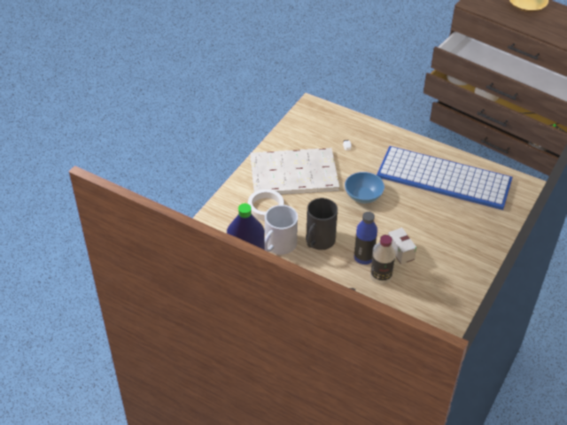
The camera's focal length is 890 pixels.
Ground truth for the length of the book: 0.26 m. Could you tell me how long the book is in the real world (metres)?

0.26 m

